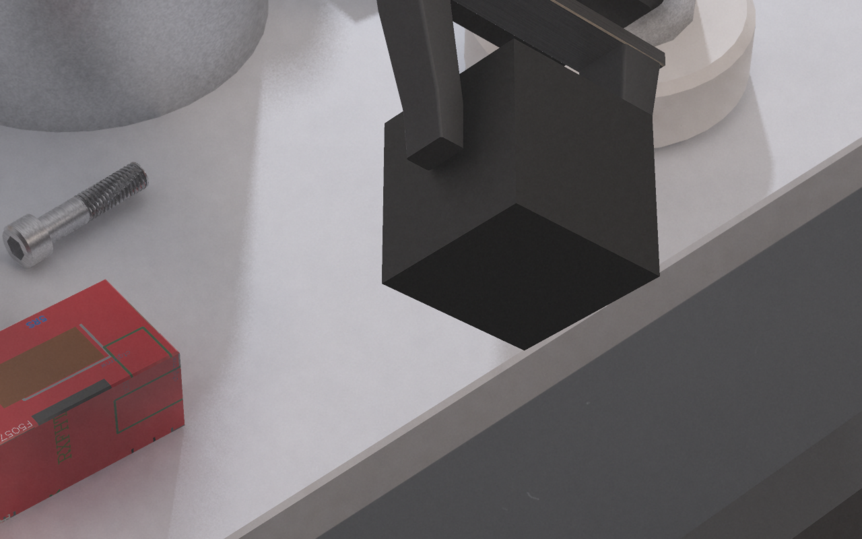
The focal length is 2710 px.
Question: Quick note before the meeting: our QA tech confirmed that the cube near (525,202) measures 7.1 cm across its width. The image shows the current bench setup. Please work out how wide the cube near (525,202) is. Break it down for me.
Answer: Physical size = 7.1 cm (your figure)
Answer: 7.1 cm
